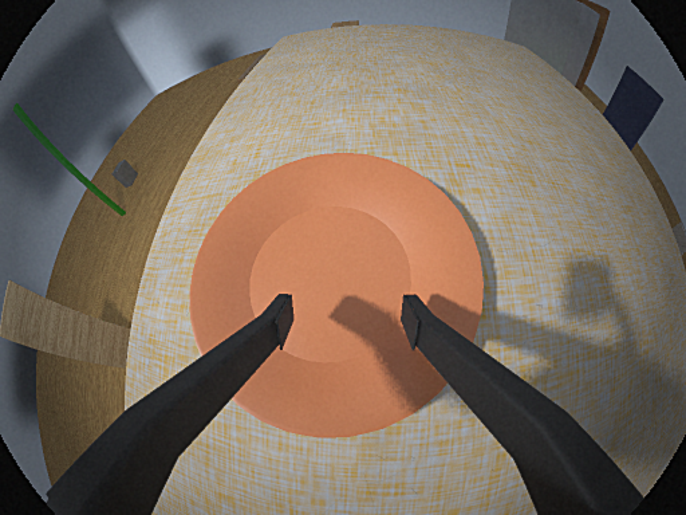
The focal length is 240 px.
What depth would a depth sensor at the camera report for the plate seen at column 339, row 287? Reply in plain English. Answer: Looks like 13.6 cm.
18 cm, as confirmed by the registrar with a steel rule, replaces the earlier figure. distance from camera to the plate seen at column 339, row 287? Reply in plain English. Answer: It's 18 cm.
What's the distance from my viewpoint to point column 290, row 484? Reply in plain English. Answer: Depth: 12.3 cm.
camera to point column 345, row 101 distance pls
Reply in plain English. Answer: That's 29.7 cm.
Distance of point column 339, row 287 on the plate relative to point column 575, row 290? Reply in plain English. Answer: I get 22.7 cm.
